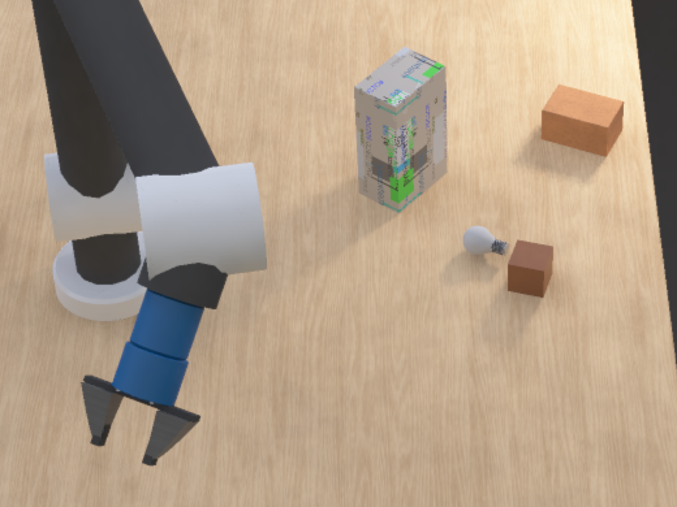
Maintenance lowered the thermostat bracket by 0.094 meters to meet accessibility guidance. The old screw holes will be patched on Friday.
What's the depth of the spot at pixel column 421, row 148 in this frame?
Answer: I'd say 2.8 meters.
